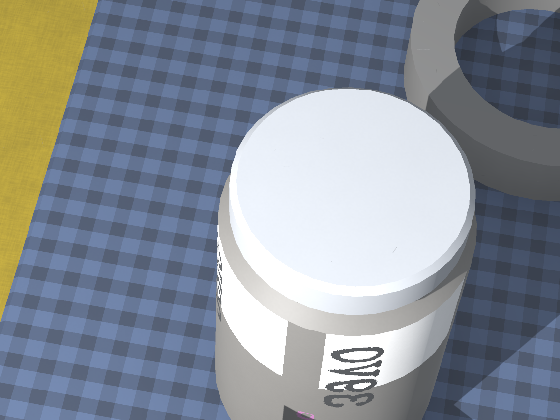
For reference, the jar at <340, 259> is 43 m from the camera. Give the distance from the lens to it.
It looks closer to 42.8 cm, so I'd double-check that 43 m.
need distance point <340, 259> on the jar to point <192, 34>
22 cm
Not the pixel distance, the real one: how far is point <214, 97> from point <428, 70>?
8.5 cm
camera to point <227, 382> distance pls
51.4 cm
